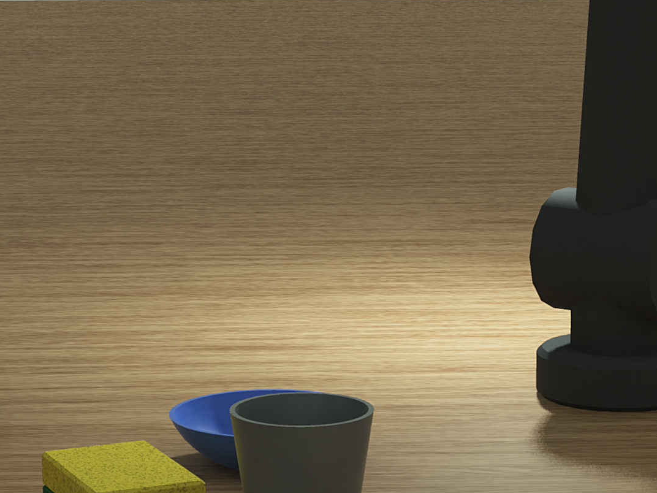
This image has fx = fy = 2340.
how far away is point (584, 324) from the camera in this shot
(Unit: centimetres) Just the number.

166

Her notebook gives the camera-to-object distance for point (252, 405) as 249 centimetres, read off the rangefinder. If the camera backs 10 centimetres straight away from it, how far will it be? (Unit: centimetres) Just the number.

259

